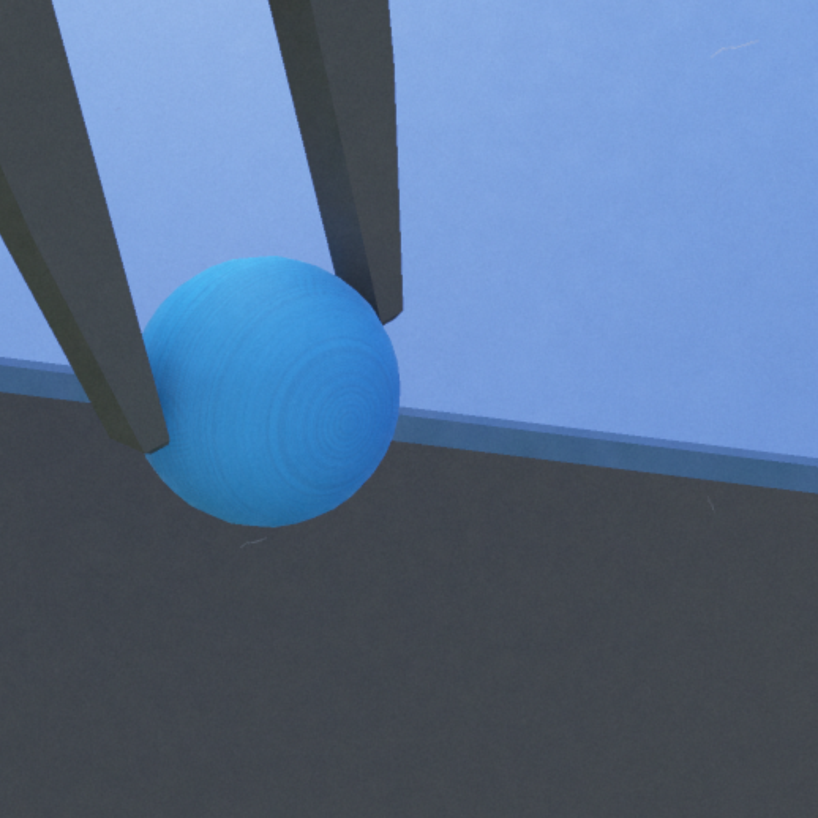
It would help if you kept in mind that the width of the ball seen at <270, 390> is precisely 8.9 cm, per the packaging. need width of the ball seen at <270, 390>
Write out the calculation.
Real span = 8.9 cm (given)
So the width is 8.9 cm.
